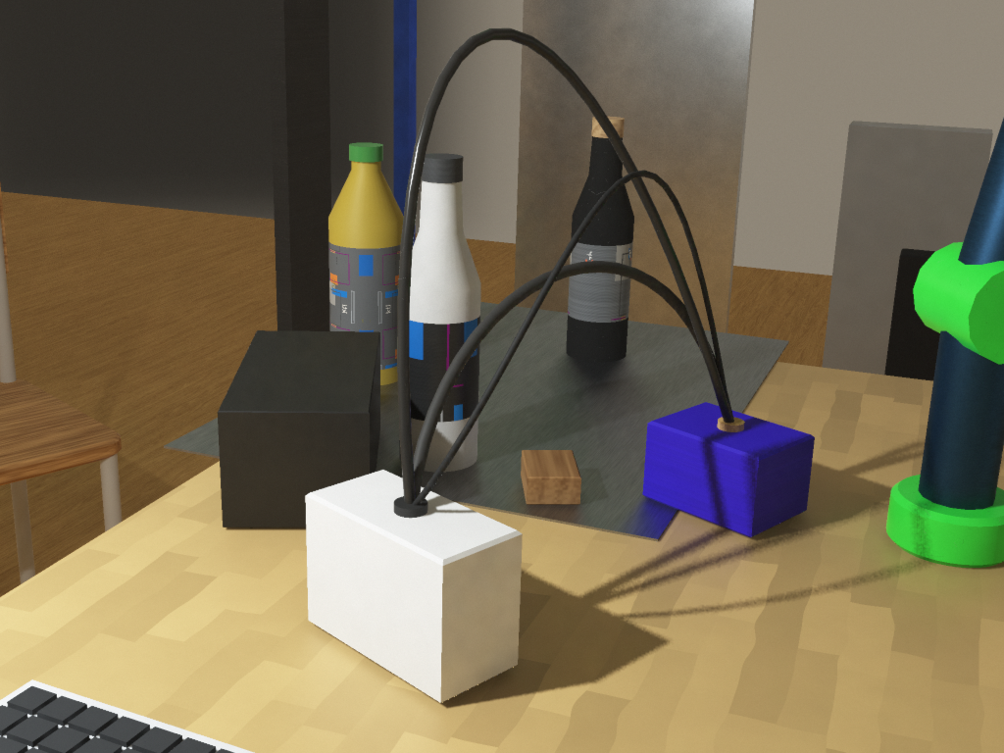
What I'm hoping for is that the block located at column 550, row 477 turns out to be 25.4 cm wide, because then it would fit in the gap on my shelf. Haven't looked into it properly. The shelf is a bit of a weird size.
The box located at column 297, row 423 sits 80.2 cm from the camera.
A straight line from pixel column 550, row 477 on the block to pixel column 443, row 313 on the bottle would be 14.1 cm long.
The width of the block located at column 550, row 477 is 4.2 cm.
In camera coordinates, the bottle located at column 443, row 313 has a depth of 88.8 cm.
